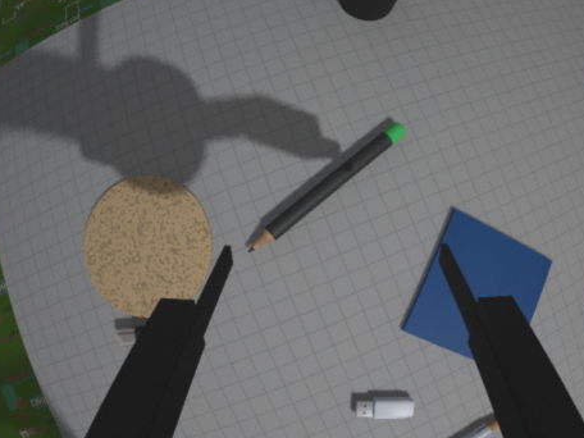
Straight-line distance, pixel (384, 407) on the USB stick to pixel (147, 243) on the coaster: 19 cm.
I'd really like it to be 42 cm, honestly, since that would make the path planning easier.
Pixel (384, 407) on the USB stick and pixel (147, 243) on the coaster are 19 cm apart.
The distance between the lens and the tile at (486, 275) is 26 cm.
